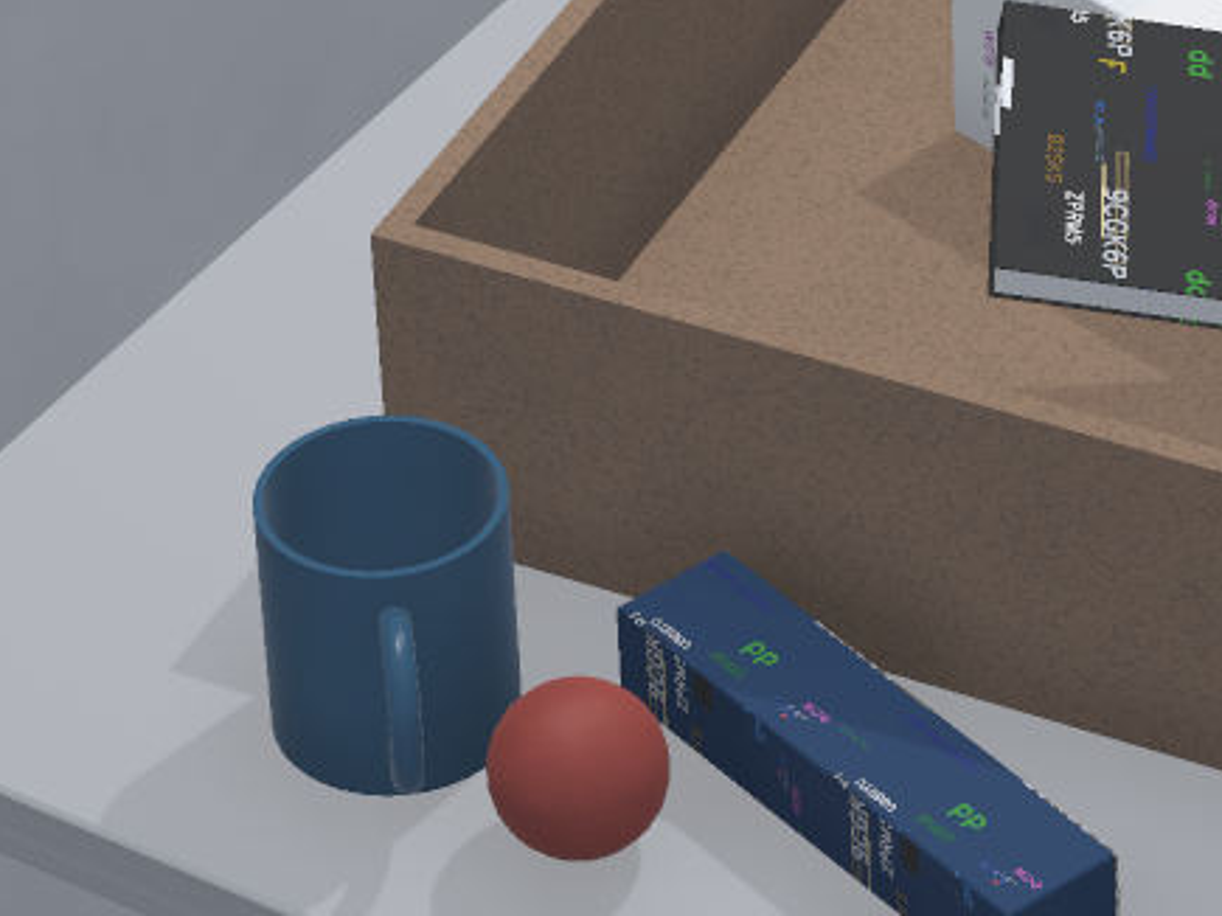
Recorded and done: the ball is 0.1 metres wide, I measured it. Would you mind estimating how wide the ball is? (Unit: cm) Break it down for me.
Real span = 10.0 cm (from the question)
So the width is 10.0 cm.
